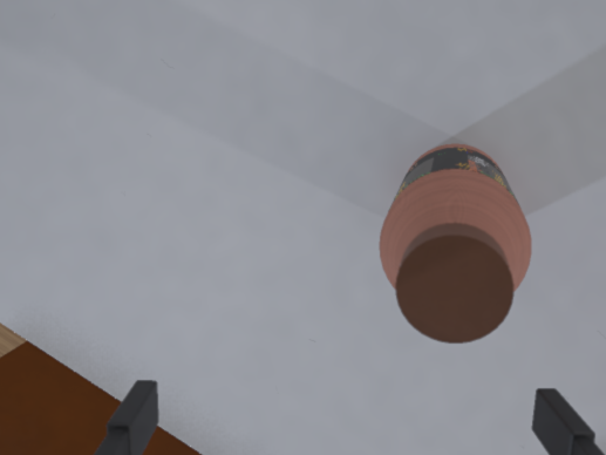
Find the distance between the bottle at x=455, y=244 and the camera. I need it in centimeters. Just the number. 14.4
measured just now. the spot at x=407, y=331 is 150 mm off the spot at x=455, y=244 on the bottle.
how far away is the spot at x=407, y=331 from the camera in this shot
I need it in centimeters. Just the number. 28.4
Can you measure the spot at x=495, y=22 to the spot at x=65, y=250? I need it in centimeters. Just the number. 24.8
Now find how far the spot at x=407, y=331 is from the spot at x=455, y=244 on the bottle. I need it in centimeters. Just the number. 15
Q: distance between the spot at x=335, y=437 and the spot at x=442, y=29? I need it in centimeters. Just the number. 21.4
